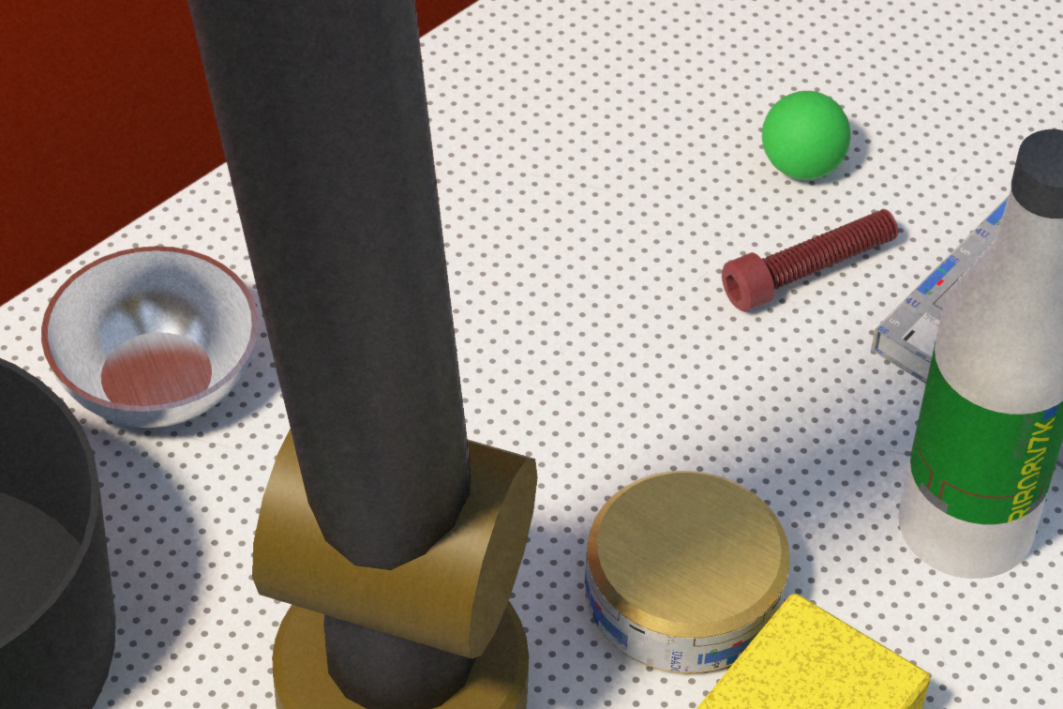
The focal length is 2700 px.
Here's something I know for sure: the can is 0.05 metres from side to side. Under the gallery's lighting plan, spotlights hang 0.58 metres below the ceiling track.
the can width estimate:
0.05 metres
